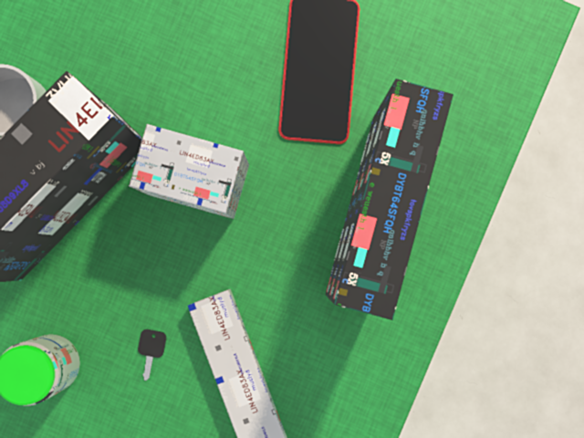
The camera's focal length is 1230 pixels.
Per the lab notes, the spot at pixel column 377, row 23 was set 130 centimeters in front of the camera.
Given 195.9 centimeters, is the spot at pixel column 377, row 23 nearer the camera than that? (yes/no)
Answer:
Yes
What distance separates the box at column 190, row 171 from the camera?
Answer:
~113 centimeters
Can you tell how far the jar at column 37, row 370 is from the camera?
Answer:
~114.9 centimeters
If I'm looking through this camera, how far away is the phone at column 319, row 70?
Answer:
~129 centimeters
